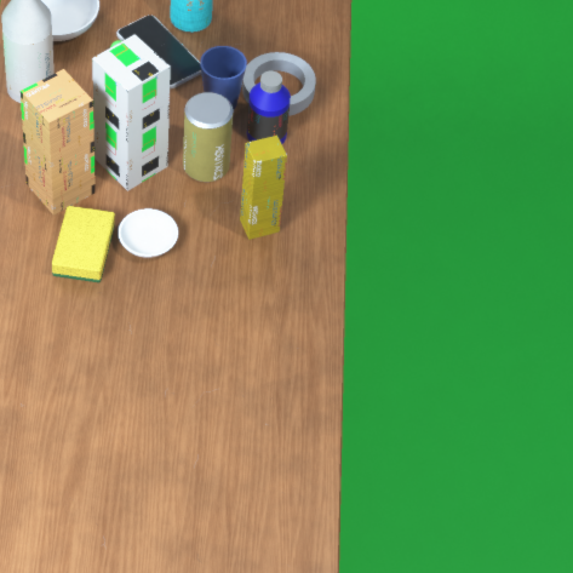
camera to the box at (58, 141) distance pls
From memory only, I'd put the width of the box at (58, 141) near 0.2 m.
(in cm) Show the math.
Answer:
True size: about 9.5 cm
Edge pixels: (24, 144), (93, 139)
Size in pixels = sqrt((93 - 24)^2 + (144 - 139)^2) = 69 px
Focal length: about 1770 px
Depth = focal length * true size / size in pixels = 1770 * 9.5 / 69 = 243.7 cm
